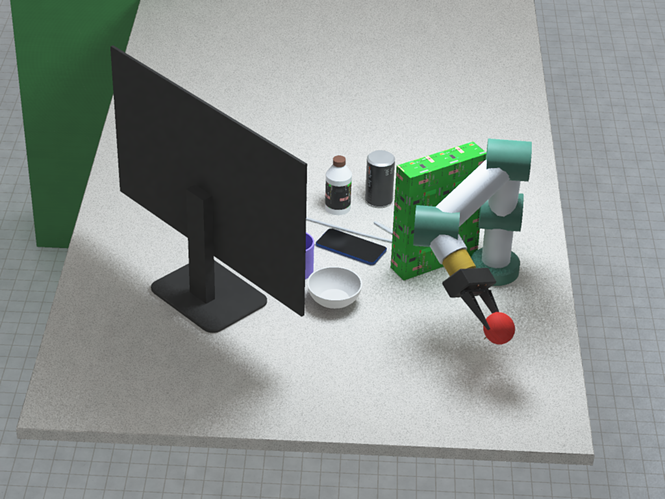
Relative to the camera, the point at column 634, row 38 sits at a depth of 6.28 metres.
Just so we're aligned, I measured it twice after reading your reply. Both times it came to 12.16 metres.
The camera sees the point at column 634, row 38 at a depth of 12.16 metres.
